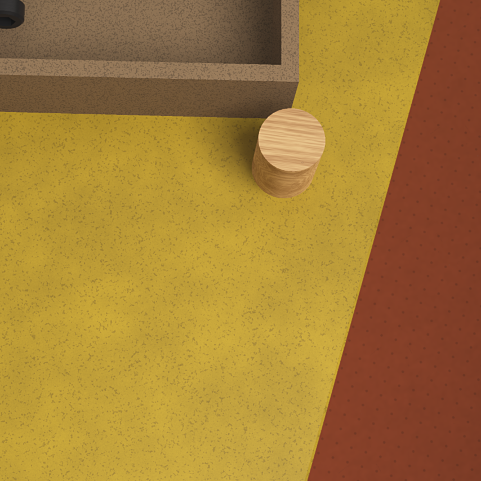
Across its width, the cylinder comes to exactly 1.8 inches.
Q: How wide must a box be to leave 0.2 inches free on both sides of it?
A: 2.2 inches
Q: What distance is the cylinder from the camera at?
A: 36.1 inches
